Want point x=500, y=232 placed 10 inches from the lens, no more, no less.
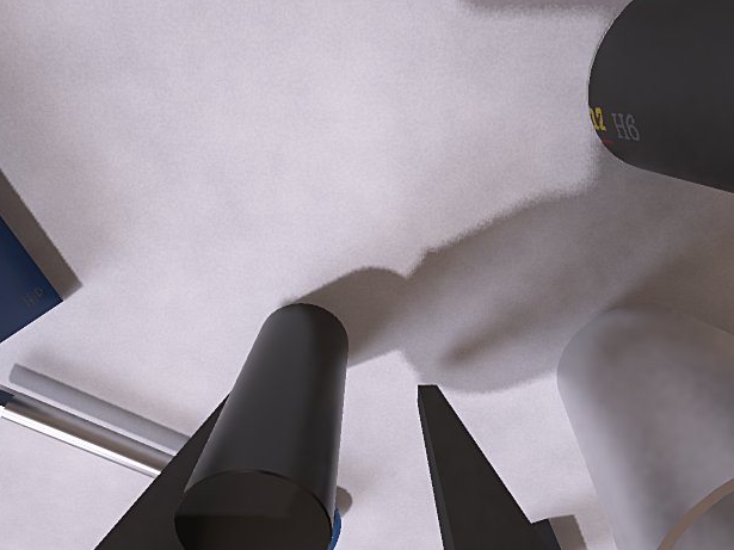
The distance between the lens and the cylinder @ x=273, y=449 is 4 inches.
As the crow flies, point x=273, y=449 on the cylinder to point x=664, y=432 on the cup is 4 inches.
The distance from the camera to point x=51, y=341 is 7 inches.
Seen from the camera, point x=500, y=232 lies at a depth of 6 inches.
